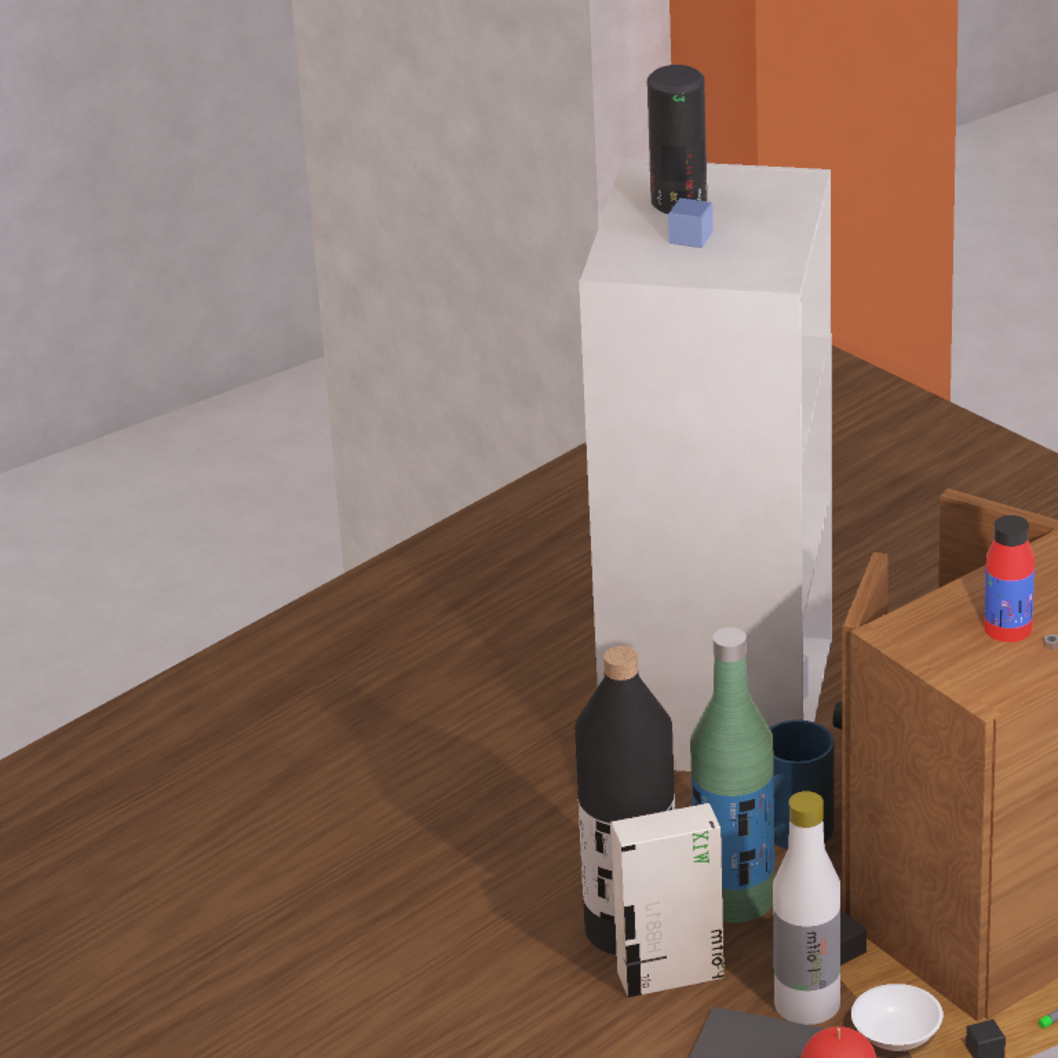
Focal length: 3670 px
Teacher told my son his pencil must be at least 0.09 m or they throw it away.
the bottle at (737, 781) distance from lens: 3.33 m
